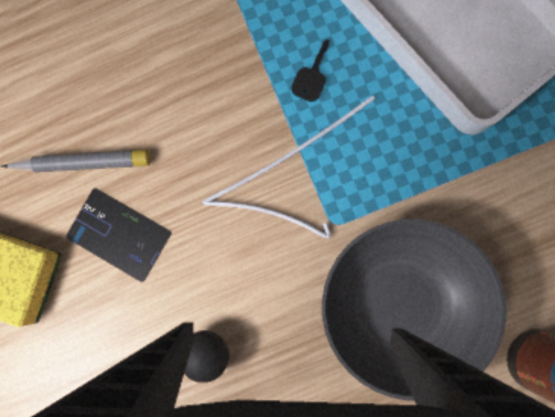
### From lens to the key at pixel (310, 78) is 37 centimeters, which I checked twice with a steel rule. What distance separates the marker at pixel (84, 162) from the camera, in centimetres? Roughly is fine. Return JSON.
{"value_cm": 36}

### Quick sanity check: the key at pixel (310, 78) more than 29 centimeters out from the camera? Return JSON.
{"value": true}

